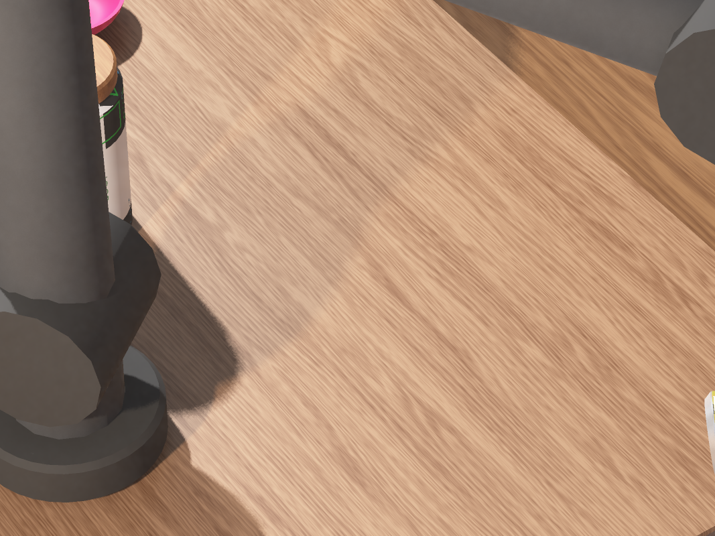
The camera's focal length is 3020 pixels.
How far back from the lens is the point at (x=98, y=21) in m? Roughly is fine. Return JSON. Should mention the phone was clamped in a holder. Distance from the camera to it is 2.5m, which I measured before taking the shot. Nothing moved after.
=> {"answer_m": 2.5}
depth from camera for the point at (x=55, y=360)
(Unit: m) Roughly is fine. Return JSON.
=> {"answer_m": 2}
